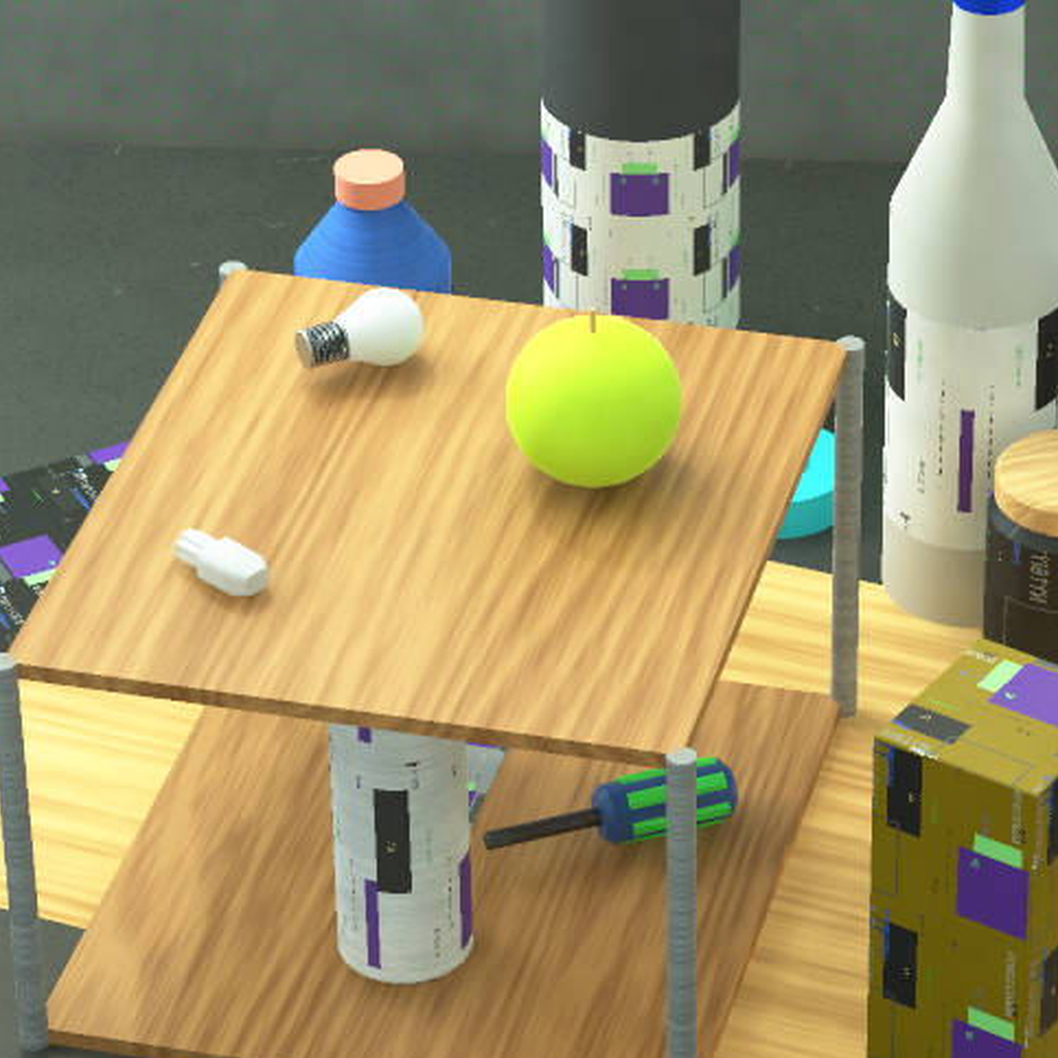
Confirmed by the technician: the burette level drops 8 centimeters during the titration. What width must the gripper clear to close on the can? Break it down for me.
Distance from the camera ≈ 218.7 cm
Endpoints: (336, 855), (470, 851)
Size in pixels = √((470 − 336)² + (855 − 851)²) = 134 px
Focal length ≈ 5650 px
Real size = distance from the camera × size in pixels ÷ focal length = 218.7 × 134 ÷ 5650 = 5.2 cm
